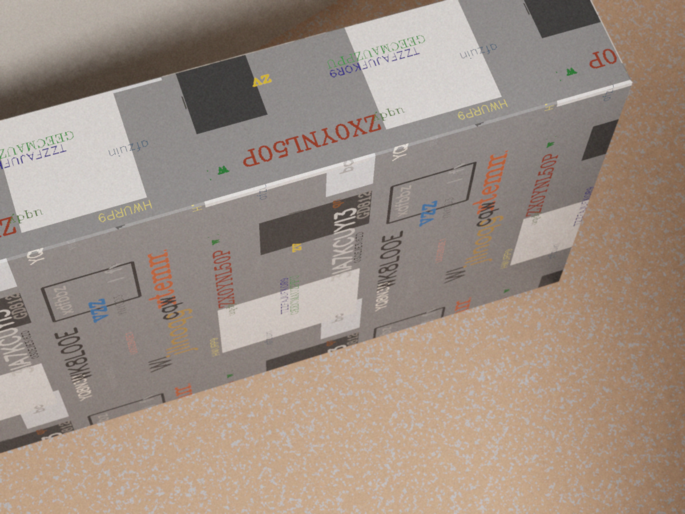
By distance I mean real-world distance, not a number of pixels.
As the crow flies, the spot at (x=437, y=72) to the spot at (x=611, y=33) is 25 cm.
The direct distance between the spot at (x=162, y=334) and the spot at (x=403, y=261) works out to 10 cm.
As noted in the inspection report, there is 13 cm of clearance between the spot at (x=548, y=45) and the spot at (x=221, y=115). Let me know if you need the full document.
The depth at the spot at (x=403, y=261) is 65 cm.
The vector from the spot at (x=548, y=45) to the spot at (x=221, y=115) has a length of 13 cm.
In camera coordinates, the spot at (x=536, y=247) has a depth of 69 cm.
